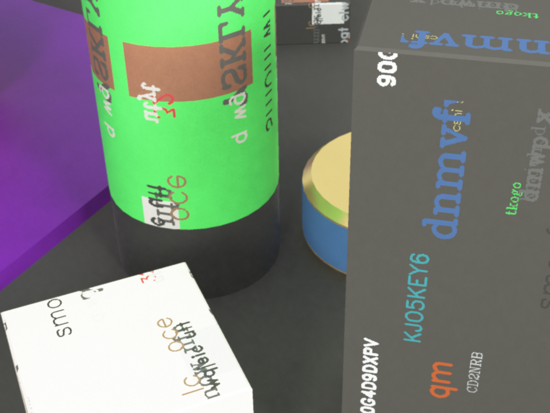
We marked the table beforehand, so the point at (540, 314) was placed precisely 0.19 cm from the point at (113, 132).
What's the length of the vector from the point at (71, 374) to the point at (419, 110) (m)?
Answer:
Roughly 0.146 m in a straight line.
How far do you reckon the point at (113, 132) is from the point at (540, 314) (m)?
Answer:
Roughly 0.193 m. The 0.19 cm figure must have the wrong number or unit.
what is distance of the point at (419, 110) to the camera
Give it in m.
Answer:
Roughly 0.249 m from the viewpoint.
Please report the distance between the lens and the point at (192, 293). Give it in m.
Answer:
0.348 m or so.
